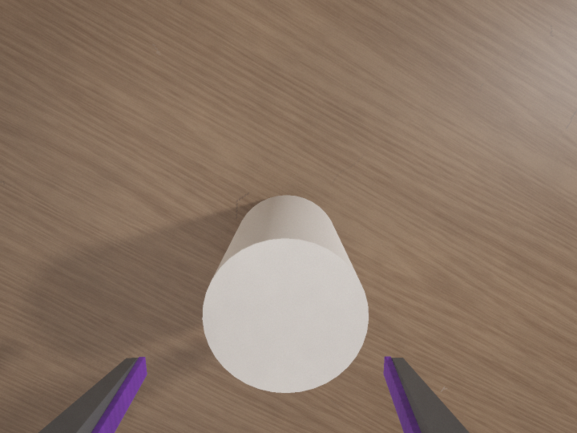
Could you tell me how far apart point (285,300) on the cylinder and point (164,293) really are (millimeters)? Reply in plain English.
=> Measured in 3D, the distance from point (285,300) on the cylinder to point (164,293) is 103 mm.
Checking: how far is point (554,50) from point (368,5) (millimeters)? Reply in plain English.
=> Taking depth into account, point (554,50) and point (368,5) are 84 mm apart.
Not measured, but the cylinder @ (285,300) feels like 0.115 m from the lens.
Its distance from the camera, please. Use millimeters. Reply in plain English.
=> In camera coordinates, the cylinder @ (285,300) has a depth of 119 mm.
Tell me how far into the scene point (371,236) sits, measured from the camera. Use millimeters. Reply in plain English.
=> The z-distance from the camera to point (371,236) is 197 mm.
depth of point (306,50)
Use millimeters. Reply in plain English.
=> The distance between the lens and point (306,50) is 180 mm.
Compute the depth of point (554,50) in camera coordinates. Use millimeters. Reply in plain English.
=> The distance between the lens and point (554,50) is 180 mm.
